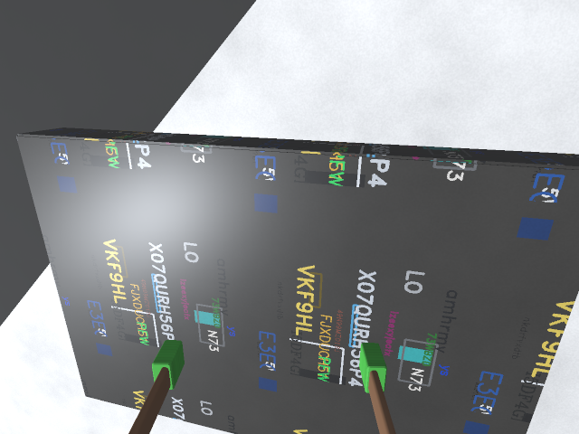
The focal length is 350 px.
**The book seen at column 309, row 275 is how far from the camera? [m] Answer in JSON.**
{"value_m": 0.15}

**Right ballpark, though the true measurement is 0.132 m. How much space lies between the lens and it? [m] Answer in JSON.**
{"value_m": 0.132}

